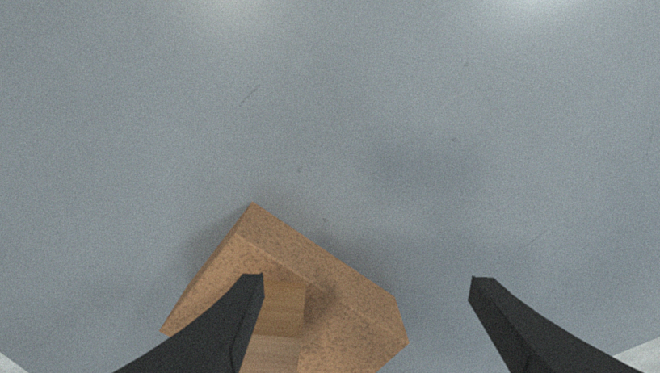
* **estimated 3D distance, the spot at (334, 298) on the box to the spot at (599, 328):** 204 millimetres.
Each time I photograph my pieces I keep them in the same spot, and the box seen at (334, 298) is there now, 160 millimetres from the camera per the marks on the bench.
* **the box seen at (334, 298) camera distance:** 160 millimetres.
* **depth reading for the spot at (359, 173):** 178 millimetres.
